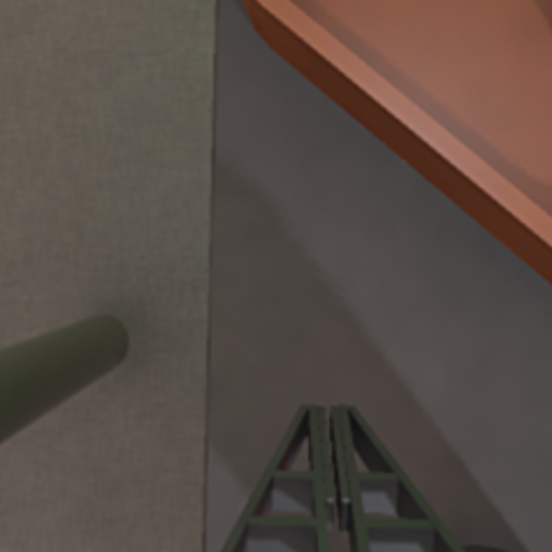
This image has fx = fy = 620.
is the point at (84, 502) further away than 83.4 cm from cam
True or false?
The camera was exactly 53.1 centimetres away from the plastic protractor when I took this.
True.
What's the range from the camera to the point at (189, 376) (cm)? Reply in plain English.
It's roughly 98.9 cm from the lens.
